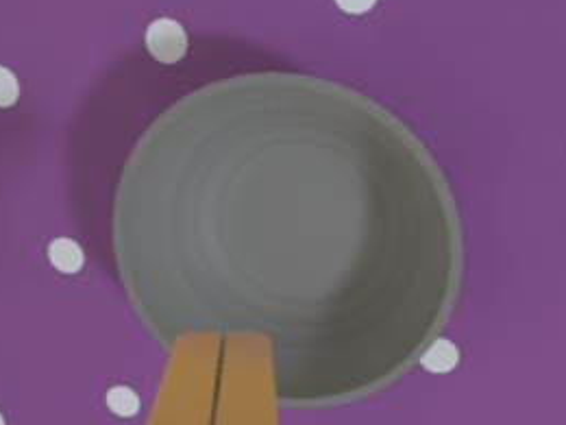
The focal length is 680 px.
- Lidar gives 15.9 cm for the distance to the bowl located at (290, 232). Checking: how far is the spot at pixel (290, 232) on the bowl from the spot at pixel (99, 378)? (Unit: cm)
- 7.2 cm.
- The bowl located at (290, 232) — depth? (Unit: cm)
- 15.9 cm.
